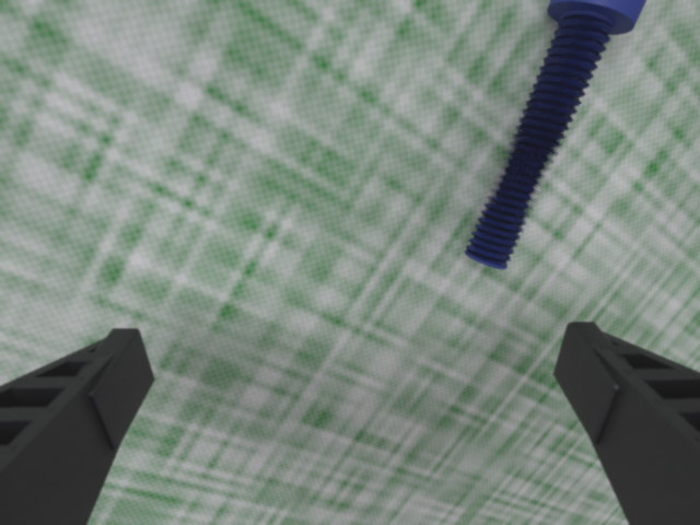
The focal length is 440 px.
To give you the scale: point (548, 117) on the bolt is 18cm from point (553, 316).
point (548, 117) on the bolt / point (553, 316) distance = 18cm.
